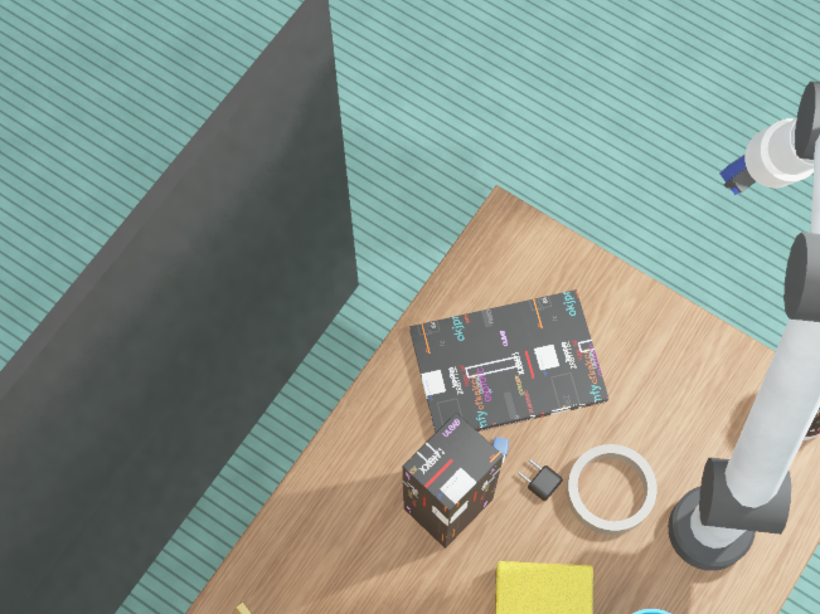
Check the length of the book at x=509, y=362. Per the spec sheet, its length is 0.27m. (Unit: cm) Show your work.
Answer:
Real size ≈ 27.0 cm, as given
No estimate is needed, so the answer is 27.0 cm.
